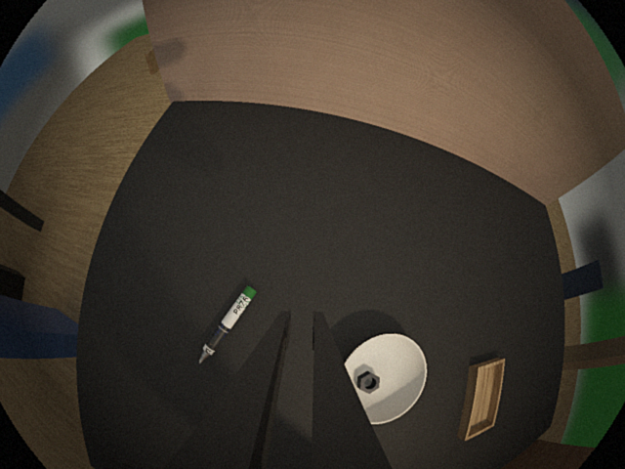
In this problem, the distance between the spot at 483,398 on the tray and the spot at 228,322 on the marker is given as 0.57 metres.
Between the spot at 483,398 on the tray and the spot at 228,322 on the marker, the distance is 0.57 metres.
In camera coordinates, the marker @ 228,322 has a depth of 0.289 metres.
